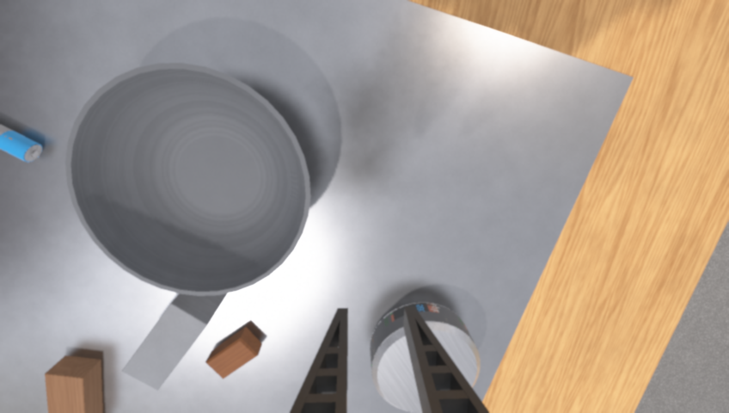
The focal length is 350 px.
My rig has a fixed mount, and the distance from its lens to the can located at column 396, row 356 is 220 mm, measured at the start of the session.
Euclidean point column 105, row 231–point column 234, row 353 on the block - 109 mm
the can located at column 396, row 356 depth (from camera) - 220 mm
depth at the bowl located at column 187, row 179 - 210 mm
